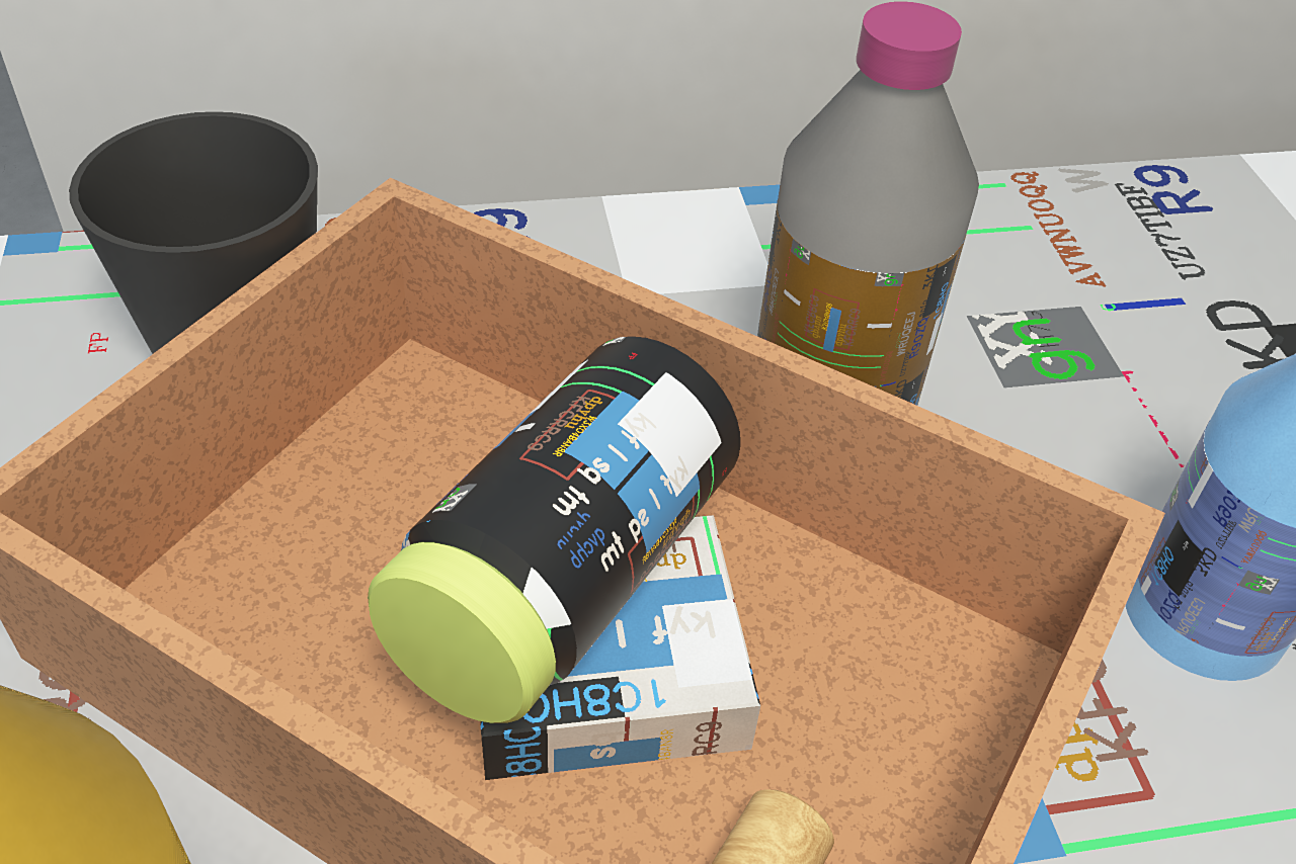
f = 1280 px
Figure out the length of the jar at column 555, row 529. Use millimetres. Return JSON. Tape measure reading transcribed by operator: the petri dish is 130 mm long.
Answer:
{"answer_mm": 132}
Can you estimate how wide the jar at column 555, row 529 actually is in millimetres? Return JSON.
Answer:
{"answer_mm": 60}
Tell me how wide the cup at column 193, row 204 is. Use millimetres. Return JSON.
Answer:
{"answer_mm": 87}
